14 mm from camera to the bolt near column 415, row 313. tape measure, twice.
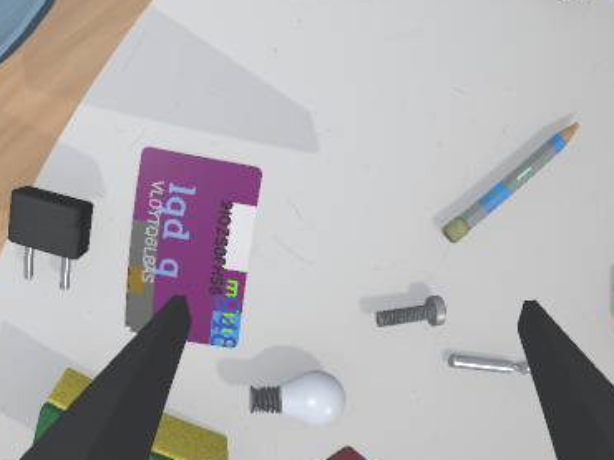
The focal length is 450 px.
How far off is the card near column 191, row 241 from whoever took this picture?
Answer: 194 mm
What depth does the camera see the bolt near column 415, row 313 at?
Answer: I think there's been a mix-up: it looks like 207 mm, not 14 mm.
